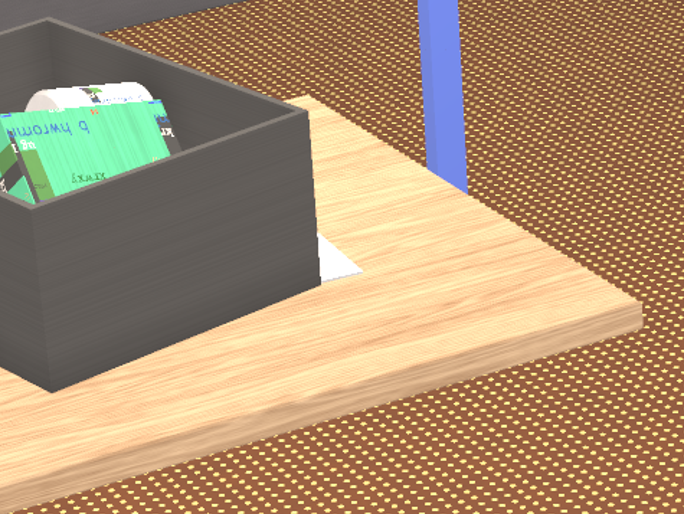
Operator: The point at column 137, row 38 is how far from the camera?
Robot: Roughly 5.86 m from the viewpoint.
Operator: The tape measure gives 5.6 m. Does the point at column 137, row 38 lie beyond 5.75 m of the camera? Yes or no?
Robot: No
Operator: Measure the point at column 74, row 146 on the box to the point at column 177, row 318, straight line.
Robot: Straight line: 0.17 m.
